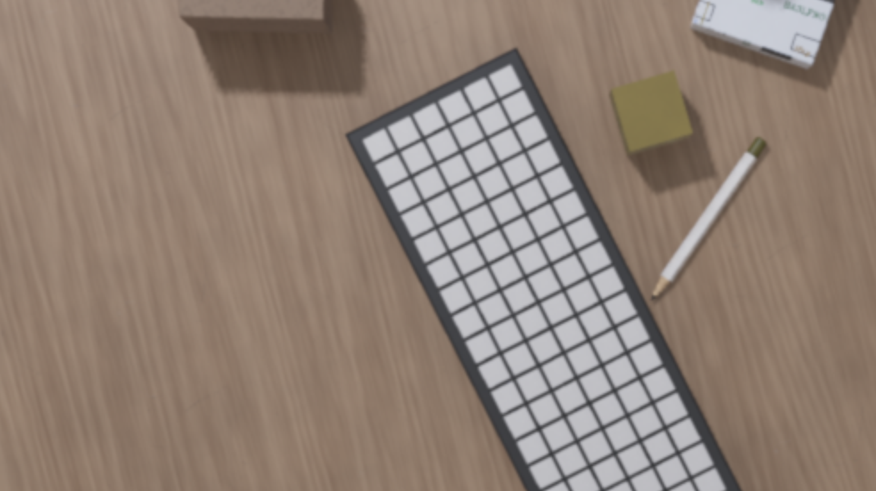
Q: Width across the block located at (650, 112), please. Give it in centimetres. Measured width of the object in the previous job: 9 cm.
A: 4
